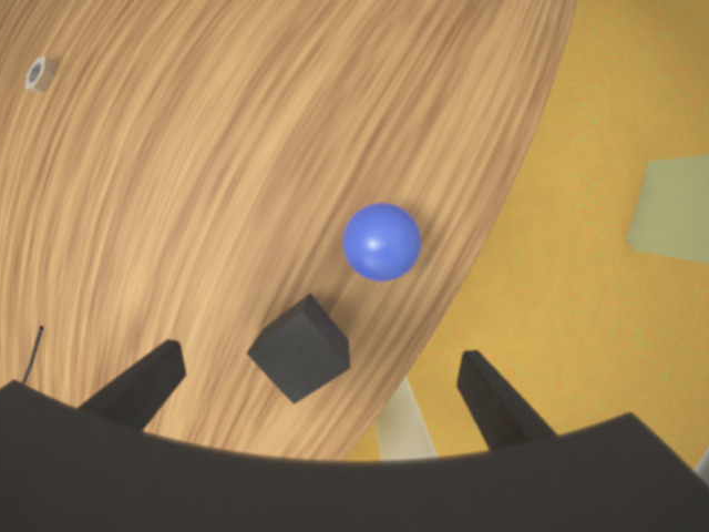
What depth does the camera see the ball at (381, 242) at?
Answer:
115 millimetres
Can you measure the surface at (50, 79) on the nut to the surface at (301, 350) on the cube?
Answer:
266 millimetres
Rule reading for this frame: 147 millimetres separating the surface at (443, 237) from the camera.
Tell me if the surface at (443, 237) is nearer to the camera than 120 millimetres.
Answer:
no
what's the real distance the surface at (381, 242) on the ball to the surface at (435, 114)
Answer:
77 millimetres
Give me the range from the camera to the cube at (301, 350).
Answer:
120 millimetres
